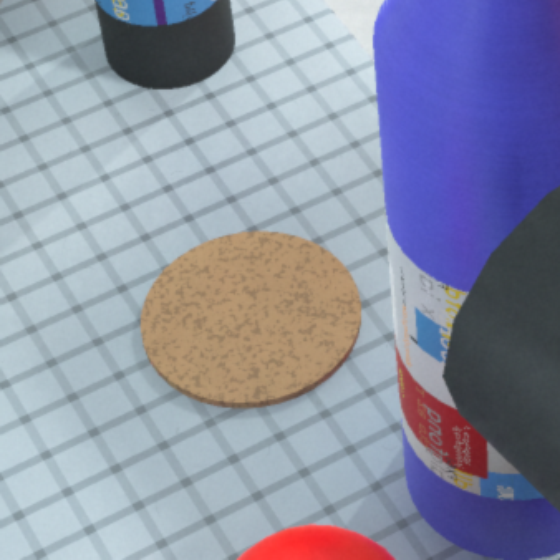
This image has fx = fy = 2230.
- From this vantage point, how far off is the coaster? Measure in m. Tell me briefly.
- About 0.92 metres.
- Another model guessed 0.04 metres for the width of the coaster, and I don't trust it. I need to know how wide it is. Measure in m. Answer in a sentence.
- I'd say 0.09 metres.
